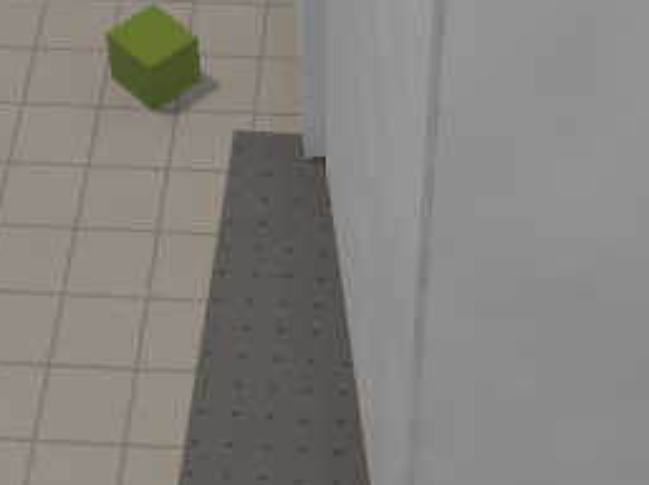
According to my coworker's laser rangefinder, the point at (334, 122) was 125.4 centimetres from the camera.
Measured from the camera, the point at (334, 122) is 125.4 centimetres away.
